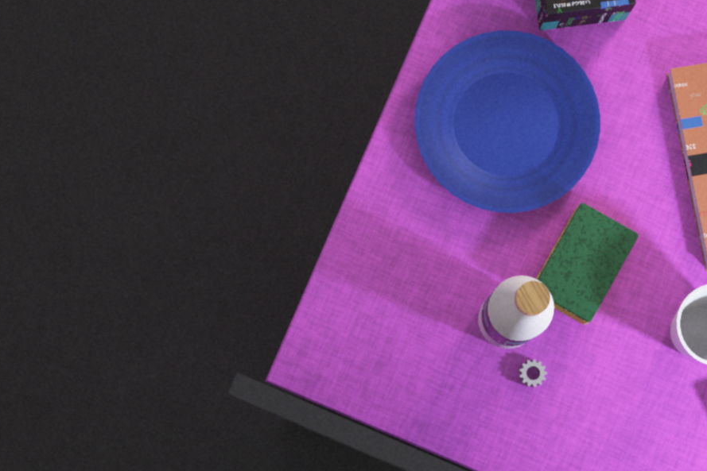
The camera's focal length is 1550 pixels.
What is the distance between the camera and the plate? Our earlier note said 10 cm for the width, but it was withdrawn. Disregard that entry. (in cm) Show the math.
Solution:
Real span ≈ 19.2 cm
Endpoints: (414, 121), (600, 121)
Apparent span = 600 - 414 = 186 px
Distance = focal length * real span / apparent span = 1550 * 19.2 / 186 = 160.0 cm
